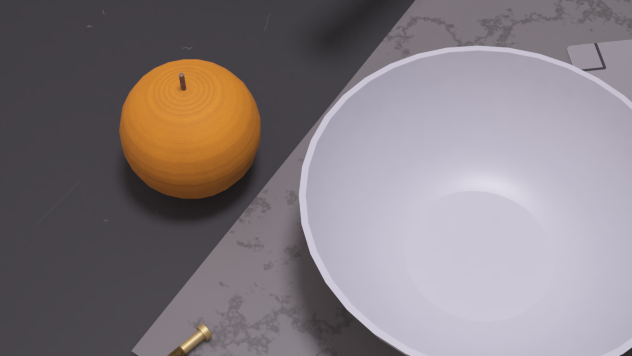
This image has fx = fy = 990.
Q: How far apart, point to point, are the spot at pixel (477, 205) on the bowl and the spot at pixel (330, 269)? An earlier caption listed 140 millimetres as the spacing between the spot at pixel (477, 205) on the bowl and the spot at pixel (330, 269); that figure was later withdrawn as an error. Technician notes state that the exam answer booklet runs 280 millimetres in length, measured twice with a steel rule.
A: About 101 millimetres.
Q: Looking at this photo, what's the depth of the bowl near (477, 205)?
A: About 494 millimetres.
